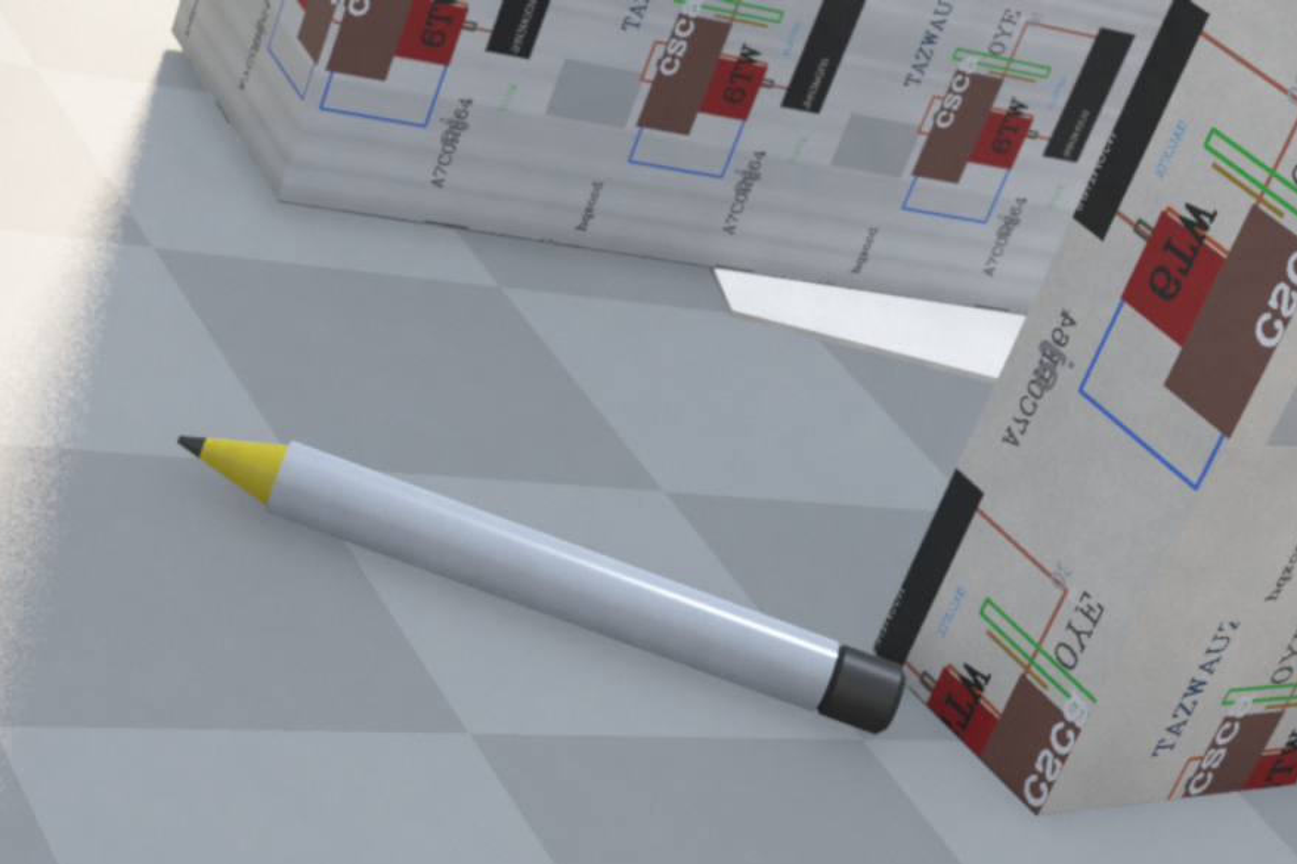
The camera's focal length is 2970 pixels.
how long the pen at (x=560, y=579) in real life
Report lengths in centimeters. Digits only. 9.5
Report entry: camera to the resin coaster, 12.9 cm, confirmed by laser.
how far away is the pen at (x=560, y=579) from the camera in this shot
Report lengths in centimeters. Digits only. 36.5
